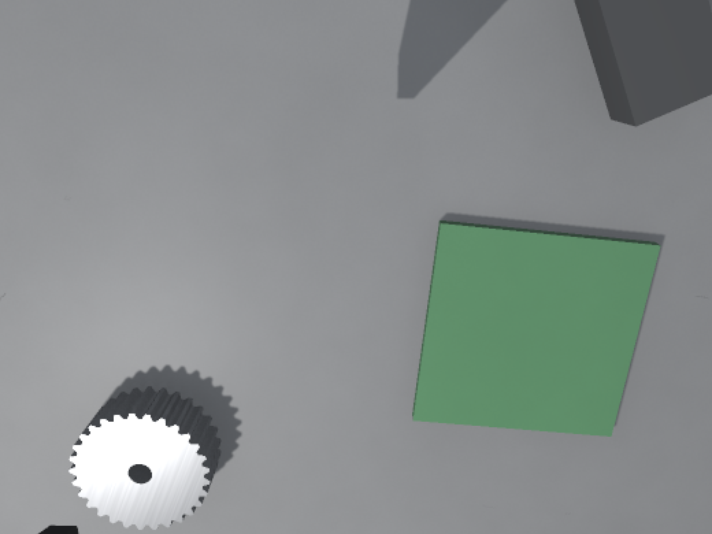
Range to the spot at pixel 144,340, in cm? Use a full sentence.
The range from the camera to the spot at pixel 144,340 is 24.2 cm.

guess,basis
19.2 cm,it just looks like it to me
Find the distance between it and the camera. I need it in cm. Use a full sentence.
The distance from the camera to the spot at pixel 144,340 is 24.2 cm.

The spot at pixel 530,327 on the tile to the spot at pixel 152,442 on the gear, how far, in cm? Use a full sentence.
Between the spot at pixel 530,327 on the tile and the spot at pixel 152,442 on the gear, the distance is 14.2 cm.

